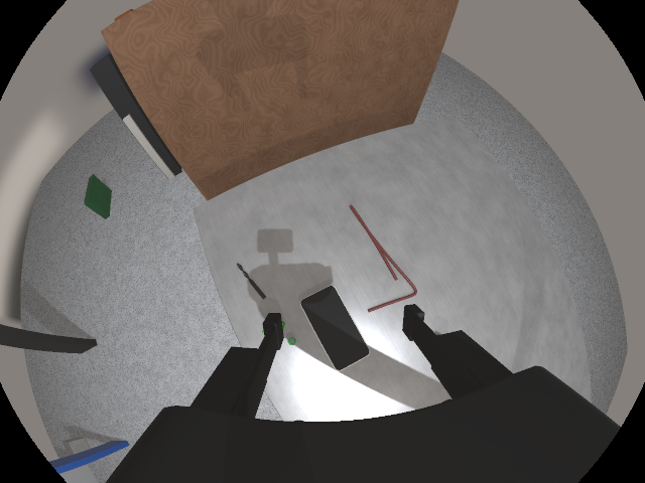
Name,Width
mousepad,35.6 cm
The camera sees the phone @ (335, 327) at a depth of 34.6 cm.
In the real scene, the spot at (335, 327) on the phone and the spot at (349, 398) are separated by 13.5 cm, point to point.
